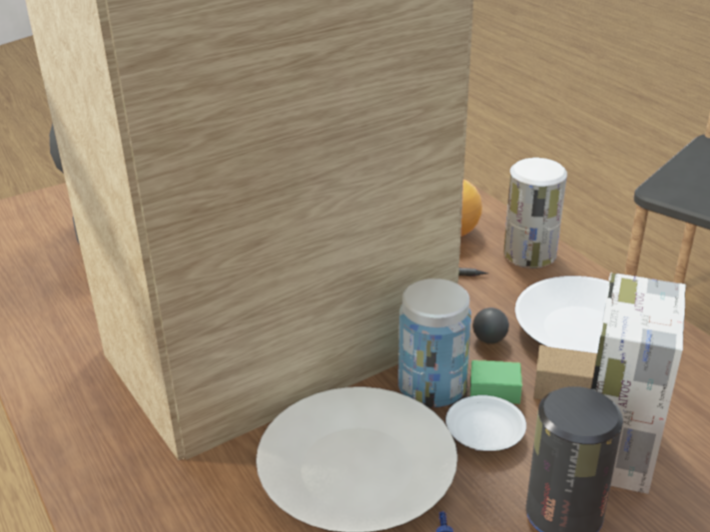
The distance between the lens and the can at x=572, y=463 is 69.3 centimetres.
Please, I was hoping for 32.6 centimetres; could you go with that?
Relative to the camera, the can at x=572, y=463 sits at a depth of 69.3 centimetres.
